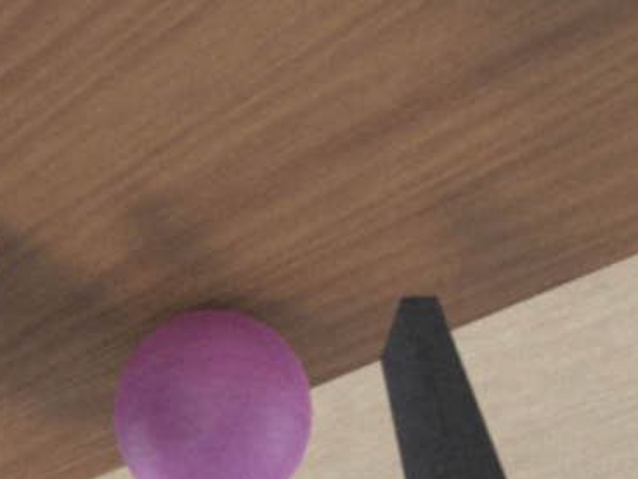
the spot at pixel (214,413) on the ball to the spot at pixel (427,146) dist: 3.3 inches
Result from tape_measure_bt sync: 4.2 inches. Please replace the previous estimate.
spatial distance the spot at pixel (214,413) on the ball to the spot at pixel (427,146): 4.2 inches
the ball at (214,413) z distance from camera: 7.6 inches
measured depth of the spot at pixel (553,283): 10.4 inches
